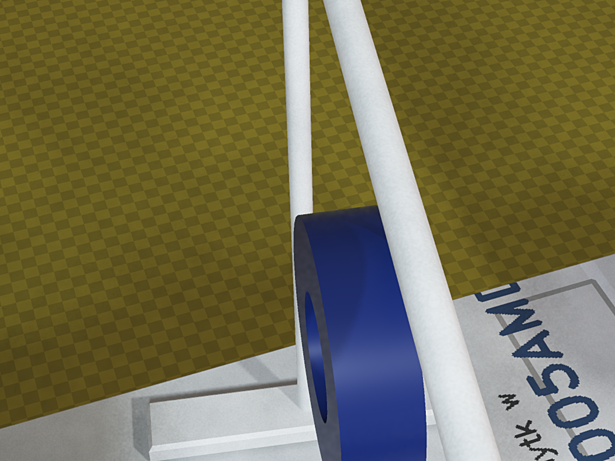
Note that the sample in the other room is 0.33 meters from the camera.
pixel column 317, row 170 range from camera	1.85 meters
